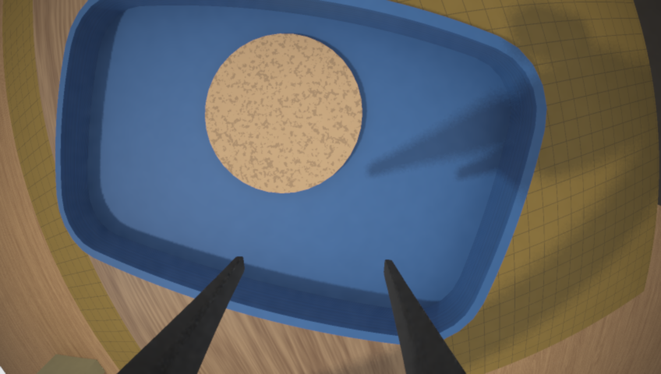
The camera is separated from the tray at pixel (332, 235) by 17 centimeters.
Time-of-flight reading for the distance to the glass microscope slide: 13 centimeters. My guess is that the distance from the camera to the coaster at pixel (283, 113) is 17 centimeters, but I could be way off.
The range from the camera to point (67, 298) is 110 centimeters.
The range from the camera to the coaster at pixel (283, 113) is 15 centimeters.
